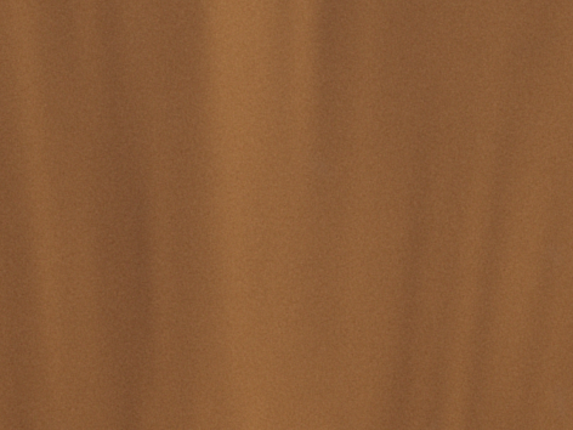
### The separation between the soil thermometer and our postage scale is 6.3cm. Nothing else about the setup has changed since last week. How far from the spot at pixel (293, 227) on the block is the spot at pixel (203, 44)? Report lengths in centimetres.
approximately 1cm

